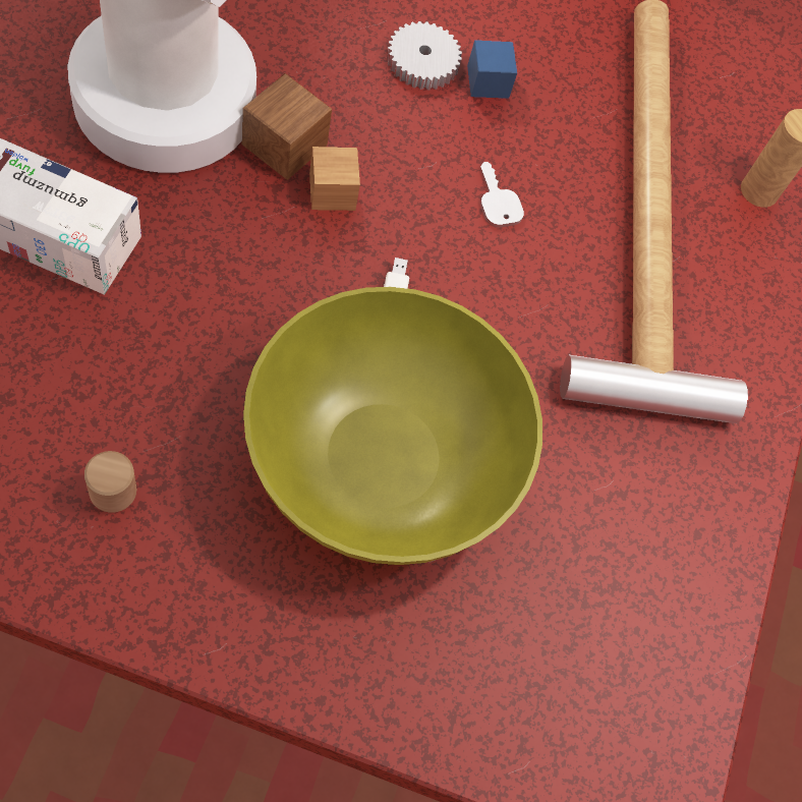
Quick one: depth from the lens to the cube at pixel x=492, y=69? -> 798 millimetres
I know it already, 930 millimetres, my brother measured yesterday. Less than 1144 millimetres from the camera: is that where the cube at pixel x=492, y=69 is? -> Yes
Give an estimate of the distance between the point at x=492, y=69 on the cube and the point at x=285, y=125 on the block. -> 179 millimetres
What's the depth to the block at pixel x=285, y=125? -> 858 millimetres
